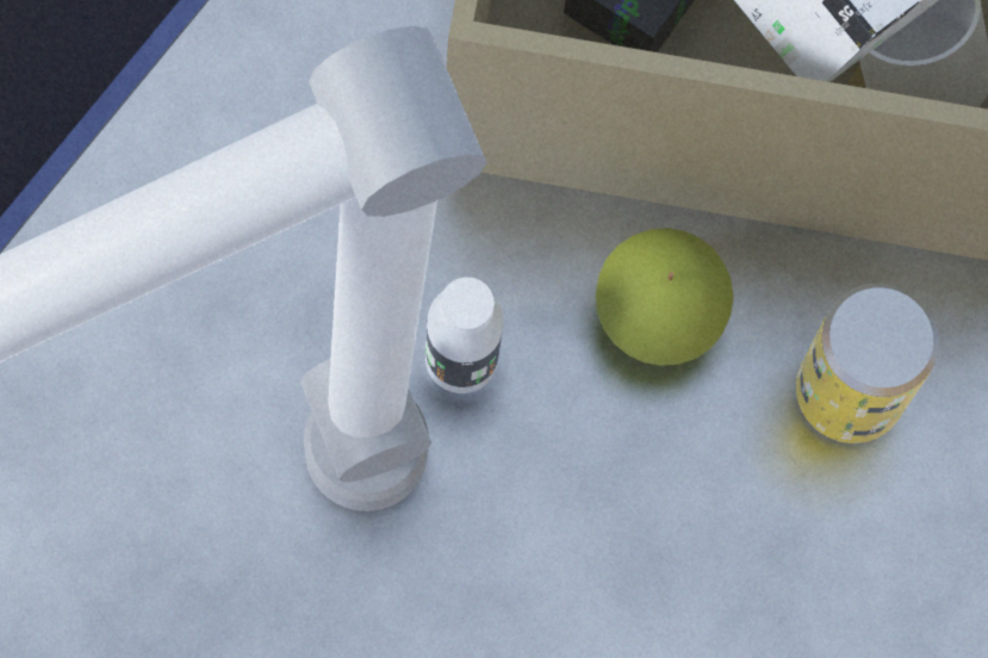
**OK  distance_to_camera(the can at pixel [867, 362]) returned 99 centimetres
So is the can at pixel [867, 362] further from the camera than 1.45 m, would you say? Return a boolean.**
False

